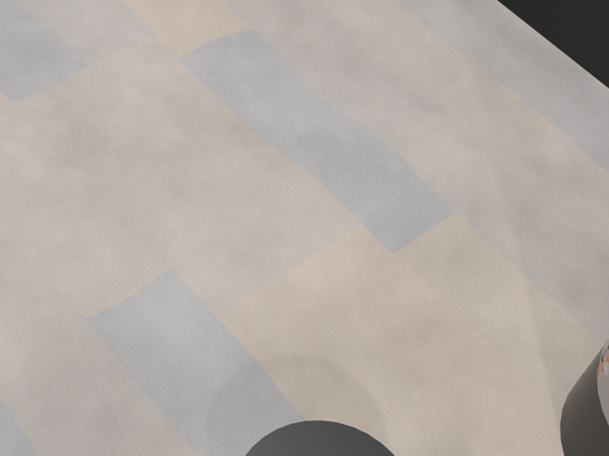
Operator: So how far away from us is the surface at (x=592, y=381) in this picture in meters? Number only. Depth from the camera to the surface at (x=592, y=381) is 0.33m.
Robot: 0.33
